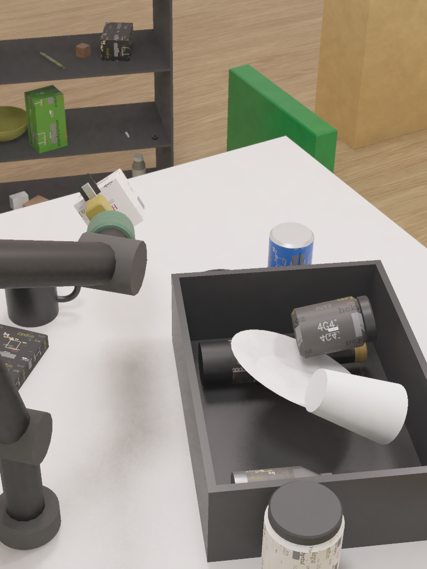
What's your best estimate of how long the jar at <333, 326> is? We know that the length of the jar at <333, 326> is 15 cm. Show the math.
Actual size = 15.0 cm (from the question)
No estimate is needed, so the answer is 15.0 cm.
